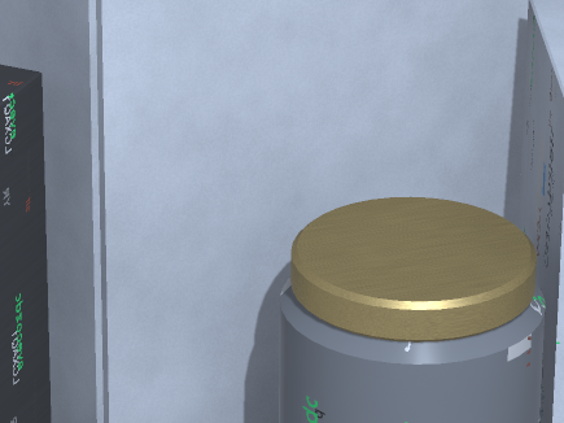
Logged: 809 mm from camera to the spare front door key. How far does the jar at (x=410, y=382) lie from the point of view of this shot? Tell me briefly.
1075 mm, roughly.
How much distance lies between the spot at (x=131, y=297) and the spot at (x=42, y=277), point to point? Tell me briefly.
Roughly 35 mm in a straight line.
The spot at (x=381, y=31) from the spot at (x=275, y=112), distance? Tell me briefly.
Roughly 49 mm.
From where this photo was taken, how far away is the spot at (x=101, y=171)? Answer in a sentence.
I'd say 1097 mm.
